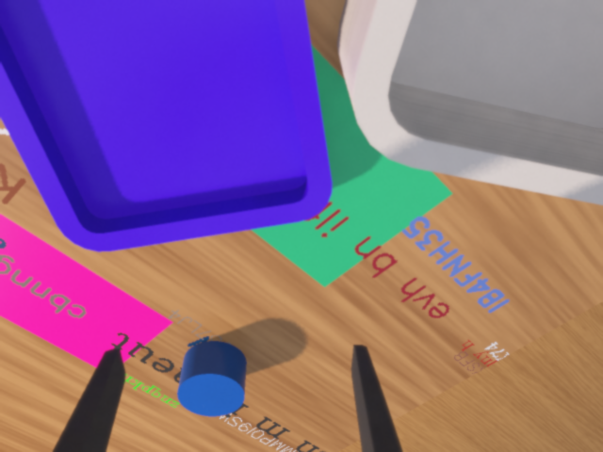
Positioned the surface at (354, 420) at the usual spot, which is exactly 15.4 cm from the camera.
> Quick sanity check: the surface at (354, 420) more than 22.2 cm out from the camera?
No
